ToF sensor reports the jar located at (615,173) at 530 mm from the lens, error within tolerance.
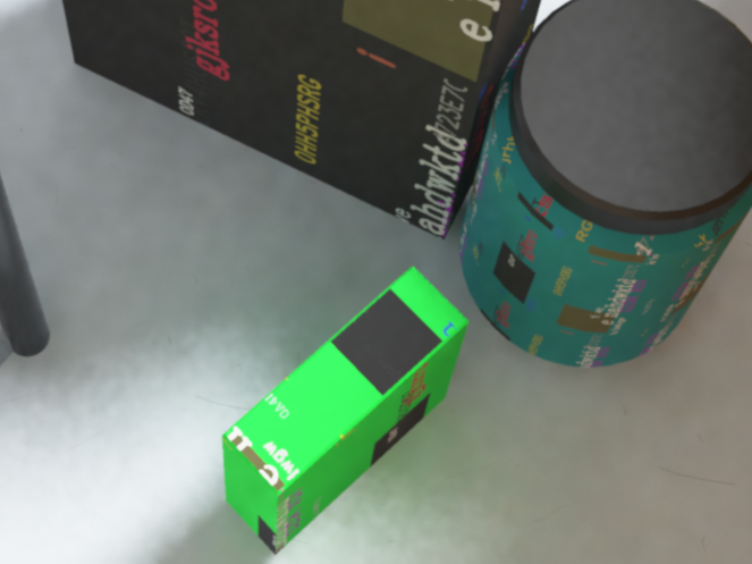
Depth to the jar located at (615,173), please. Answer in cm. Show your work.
Distance = 53.0 cm, as given
So the depth is 53.0 cm.
